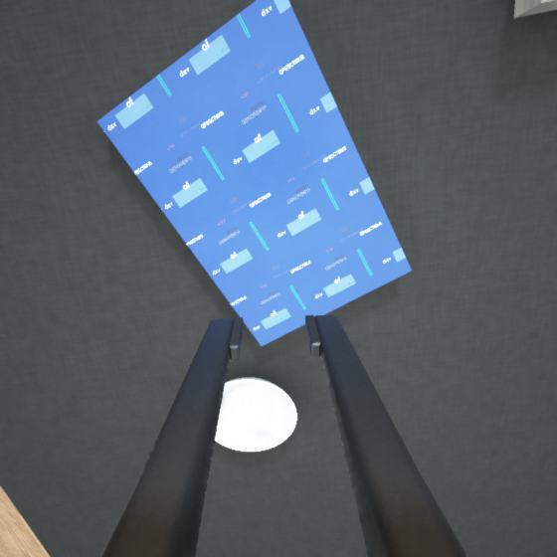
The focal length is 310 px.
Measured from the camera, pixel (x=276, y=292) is 0.291 m away.
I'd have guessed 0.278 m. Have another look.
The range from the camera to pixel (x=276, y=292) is 0.291 m.
